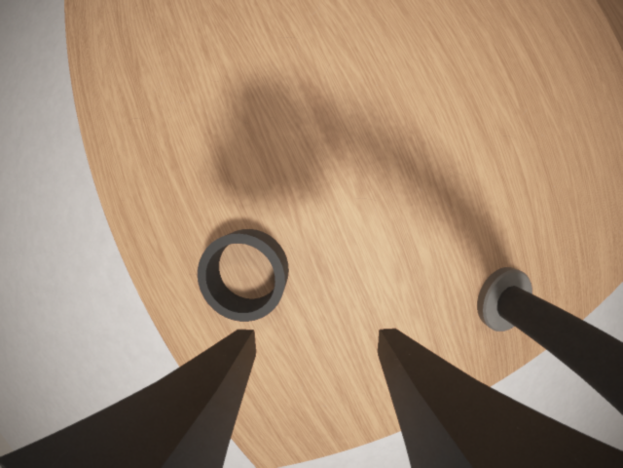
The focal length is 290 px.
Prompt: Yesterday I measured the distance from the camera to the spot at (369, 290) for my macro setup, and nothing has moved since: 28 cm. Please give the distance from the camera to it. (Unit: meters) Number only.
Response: 0.28

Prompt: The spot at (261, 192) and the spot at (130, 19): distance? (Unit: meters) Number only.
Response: 0.286

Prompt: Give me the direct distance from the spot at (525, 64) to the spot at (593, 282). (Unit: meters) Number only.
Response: 0.31

